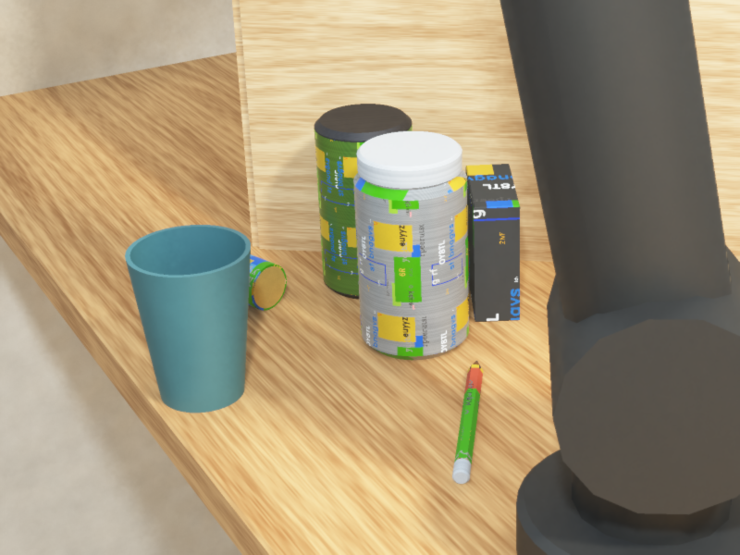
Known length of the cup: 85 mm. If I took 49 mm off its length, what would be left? Going by the figure you gave, it's 36 mm.
